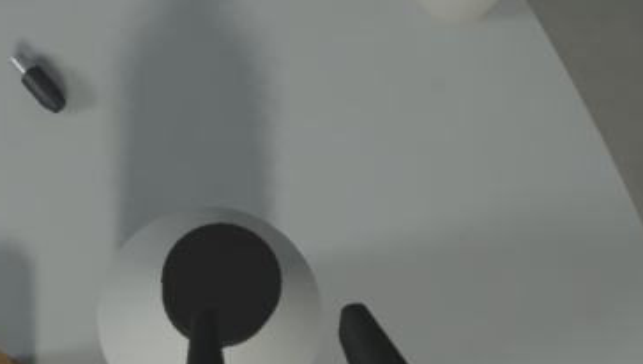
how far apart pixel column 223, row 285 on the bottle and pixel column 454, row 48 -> 26.3 cm.
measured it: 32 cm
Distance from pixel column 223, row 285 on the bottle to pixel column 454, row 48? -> 32 cm.
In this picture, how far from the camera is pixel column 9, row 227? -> 38.2 cm.
